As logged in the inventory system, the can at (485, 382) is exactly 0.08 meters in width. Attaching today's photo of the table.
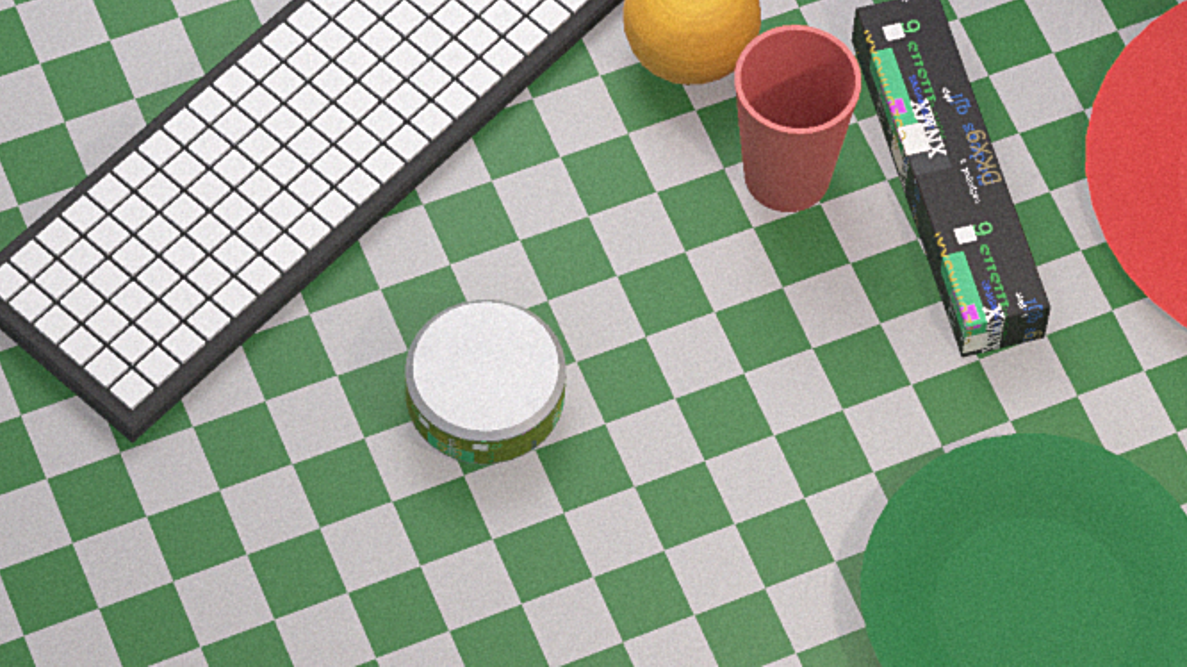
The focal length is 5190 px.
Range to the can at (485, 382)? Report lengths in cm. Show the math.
Physical size ~ 8.0 cm (your figure)
Endpoints: (405, 381), (564, 381)
Size in pixels = 564 - 405 = 159 px
Depth = focal length * physical size / size in pixels = 5190 * 8.0 / 159 = 261.1 cm
